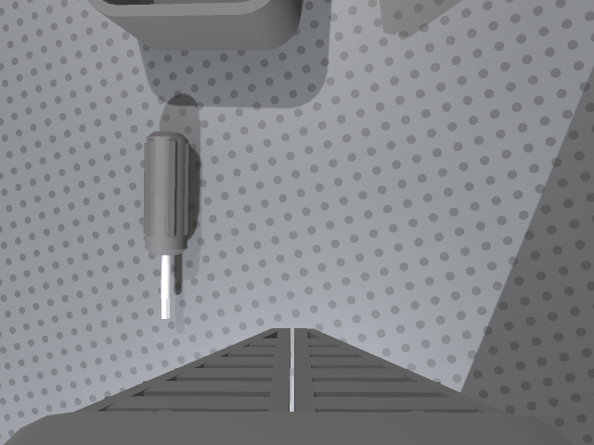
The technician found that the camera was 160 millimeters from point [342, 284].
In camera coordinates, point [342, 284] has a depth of 160 millimeters.
